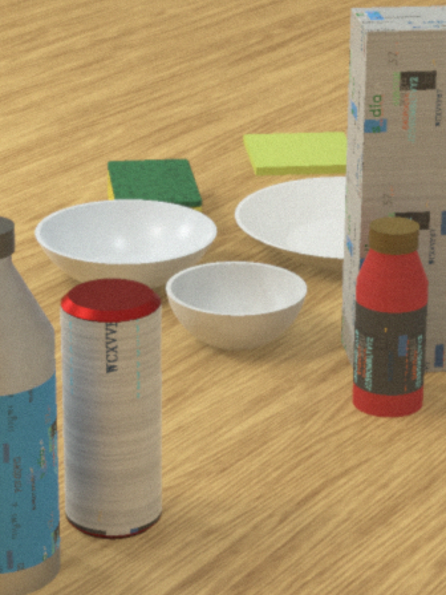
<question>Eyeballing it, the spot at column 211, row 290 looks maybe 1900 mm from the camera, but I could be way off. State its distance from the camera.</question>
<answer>roughly 1379 mm</answer>
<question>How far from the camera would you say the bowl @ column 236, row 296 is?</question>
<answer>roughly 1382 mm</answer>
